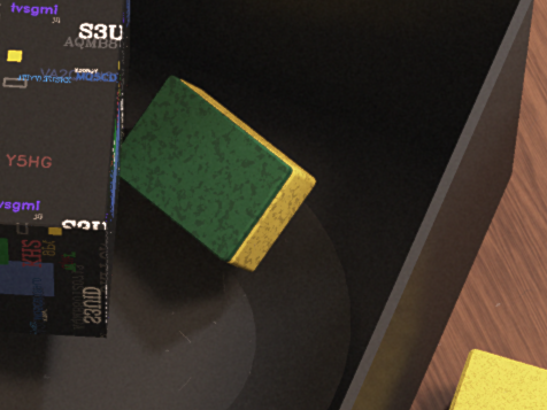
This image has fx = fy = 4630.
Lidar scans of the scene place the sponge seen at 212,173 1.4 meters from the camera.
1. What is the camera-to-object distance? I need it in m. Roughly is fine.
1.4 meters
